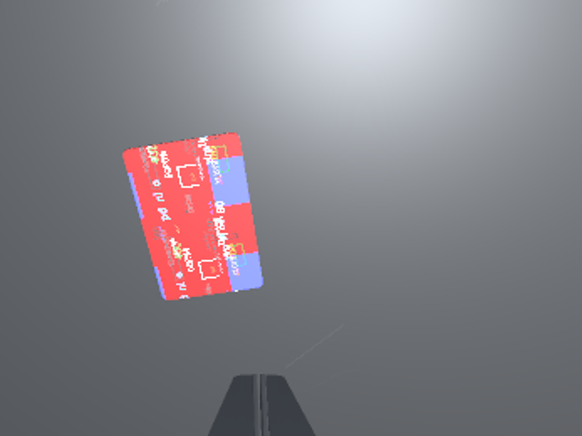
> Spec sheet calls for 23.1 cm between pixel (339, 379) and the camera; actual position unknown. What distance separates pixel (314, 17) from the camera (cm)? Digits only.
22.1
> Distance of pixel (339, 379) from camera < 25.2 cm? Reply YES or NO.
NO
